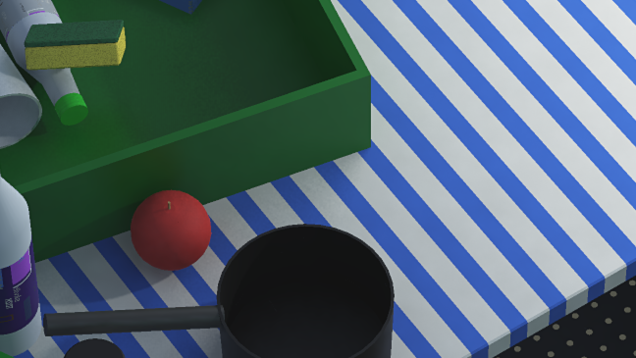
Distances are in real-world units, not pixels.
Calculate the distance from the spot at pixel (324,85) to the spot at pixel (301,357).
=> 0.27 metres
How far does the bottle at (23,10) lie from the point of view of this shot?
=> 4.08 metres
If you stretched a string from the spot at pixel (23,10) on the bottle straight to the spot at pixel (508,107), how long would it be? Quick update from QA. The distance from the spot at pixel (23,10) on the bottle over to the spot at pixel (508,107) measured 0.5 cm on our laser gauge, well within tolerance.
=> About 0.5 metres, going by the photo. Is 0.5 cm a typo?
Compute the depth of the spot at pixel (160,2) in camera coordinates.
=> 4.16 metres
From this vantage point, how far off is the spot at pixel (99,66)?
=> 4 metres
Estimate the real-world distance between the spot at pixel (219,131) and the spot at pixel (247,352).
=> 0.25 metres
